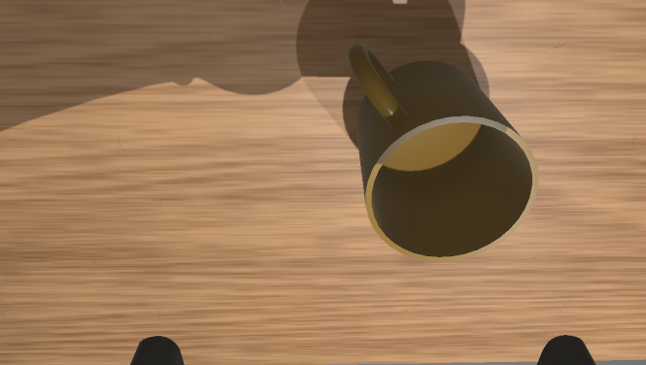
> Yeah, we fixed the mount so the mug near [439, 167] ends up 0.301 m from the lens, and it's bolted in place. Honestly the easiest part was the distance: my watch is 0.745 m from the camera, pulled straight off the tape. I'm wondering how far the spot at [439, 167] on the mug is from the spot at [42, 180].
Approx. 0.272 m.
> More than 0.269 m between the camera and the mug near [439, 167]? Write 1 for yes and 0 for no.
1
